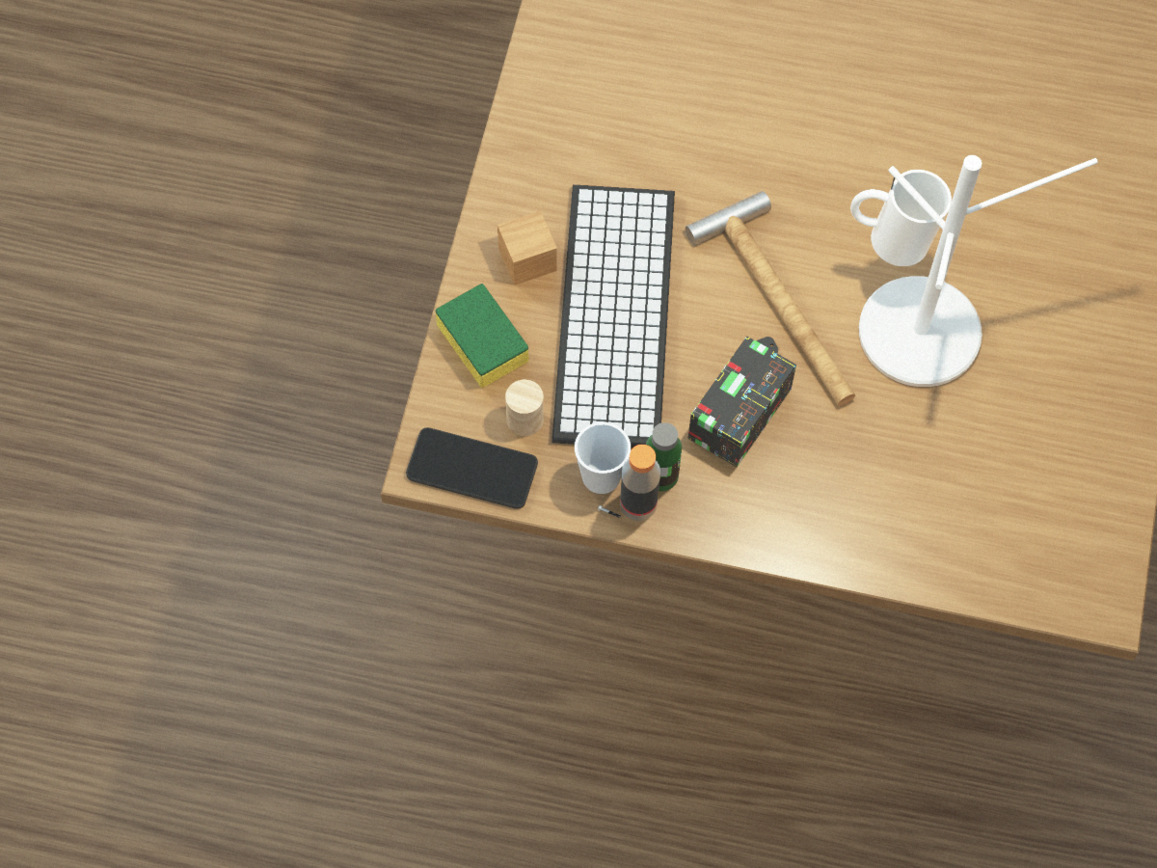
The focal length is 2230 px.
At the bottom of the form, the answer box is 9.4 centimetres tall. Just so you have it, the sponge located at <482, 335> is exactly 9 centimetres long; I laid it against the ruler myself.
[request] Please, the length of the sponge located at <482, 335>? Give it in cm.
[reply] The longest visible dimension of the sponge located at <482, 335> is 9 centimetres.
